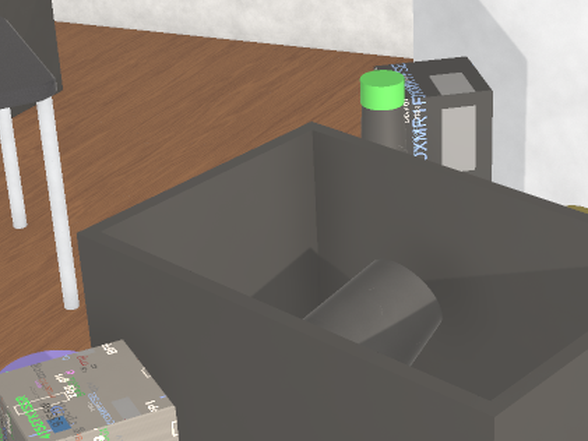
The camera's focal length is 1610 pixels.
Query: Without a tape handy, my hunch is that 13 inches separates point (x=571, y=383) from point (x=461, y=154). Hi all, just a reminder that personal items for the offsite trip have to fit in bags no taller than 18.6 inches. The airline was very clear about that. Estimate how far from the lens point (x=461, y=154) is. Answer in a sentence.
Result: Seen from the camera, point (x=461, y=154) lies at a depth of 46.1 inches.
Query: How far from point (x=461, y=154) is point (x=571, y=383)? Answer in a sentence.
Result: The direct distance between point (x=571, y=383) and point (x=461, y=154) works out to 15.8 inches.
